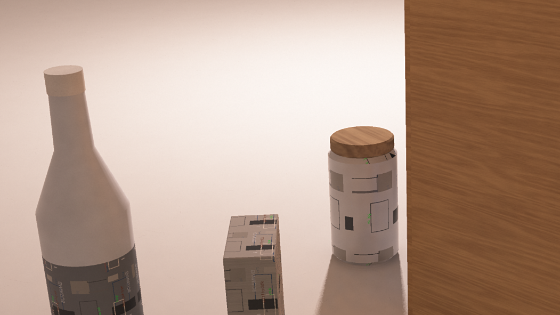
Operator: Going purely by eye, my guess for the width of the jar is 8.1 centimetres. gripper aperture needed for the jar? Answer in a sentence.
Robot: The jar has a width of 7.5 centimetres.
